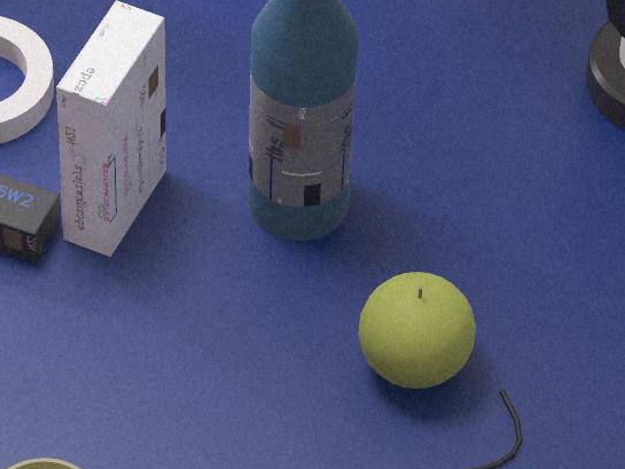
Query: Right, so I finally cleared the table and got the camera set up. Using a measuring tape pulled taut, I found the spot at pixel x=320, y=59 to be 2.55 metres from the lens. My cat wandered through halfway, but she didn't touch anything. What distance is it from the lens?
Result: 2.55 metres
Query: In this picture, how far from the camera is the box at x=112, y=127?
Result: ~2.59 metres
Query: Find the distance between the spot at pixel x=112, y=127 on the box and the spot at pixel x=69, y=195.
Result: ~0.1 metres
